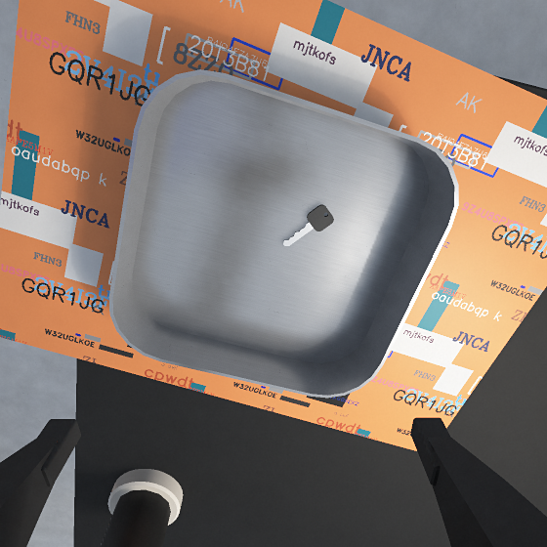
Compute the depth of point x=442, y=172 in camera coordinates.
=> Approximately 0.303 m
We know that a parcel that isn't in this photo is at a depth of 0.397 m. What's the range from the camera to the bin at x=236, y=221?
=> Approximately 0.354 m
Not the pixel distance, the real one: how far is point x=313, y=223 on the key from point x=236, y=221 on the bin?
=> Approximately 0.071 m
